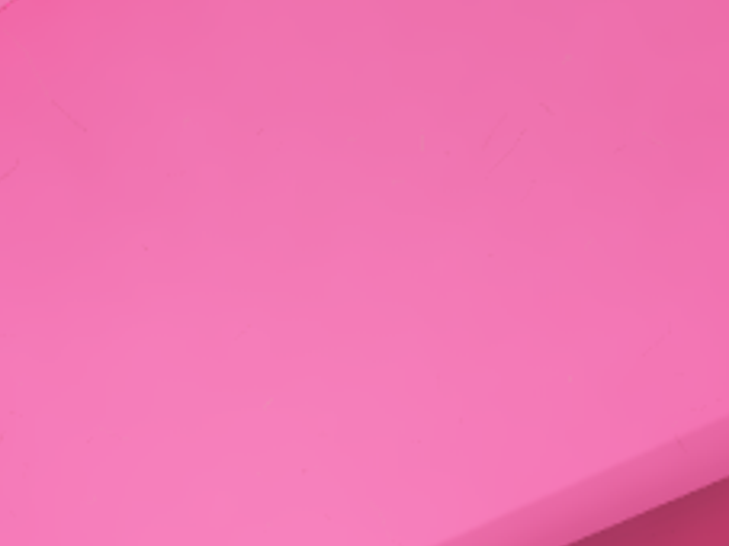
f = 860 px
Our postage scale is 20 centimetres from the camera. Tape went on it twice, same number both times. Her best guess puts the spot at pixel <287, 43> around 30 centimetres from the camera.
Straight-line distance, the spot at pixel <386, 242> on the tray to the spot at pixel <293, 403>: 5 centimetres.
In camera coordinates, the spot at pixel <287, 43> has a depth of 17.8 centimetres.
